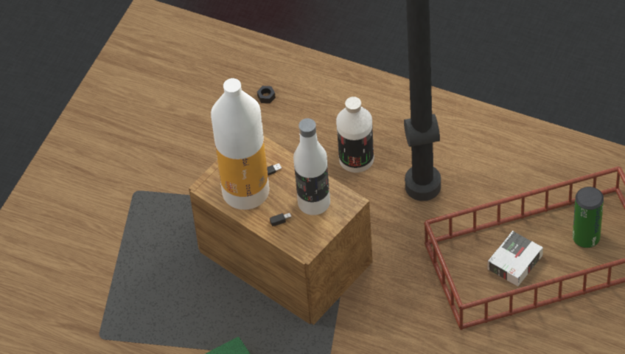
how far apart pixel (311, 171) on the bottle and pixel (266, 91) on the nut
1.9 ft
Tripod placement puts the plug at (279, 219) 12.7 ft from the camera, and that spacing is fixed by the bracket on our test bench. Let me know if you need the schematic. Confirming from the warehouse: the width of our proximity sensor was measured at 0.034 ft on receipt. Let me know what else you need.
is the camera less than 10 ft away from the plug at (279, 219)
Nope
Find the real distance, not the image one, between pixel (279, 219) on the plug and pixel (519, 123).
2 ft
